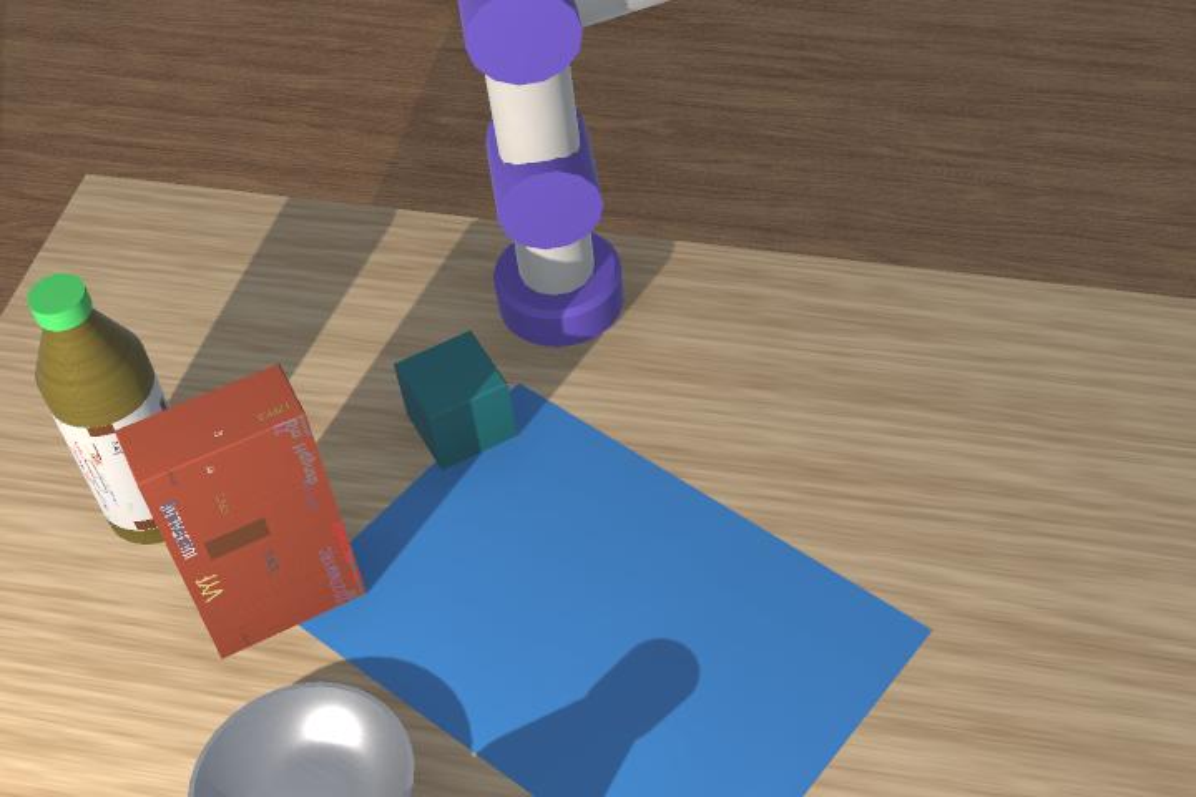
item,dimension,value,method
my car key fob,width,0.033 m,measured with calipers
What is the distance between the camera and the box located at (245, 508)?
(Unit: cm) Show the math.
Real size ≈ 8.9 cm
Edges: (166, 545), (325, 473)
Size in the image = √((325 − 166)² + (545 − 473)²) = 175 px
Focal length ≈ 1690 px
Distance = focal length × real size ÷ size in the image = 1690 × 8.9 ÷ 175 = 85.9 cm
